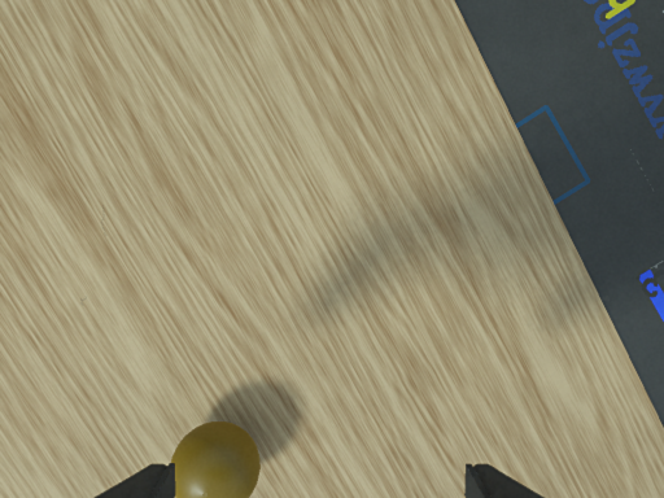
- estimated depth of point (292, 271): 0.228 m.
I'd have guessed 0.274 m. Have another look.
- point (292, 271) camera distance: 0.228 m.
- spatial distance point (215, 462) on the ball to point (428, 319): 0.11 m.
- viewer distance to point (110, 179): 0.222 m.
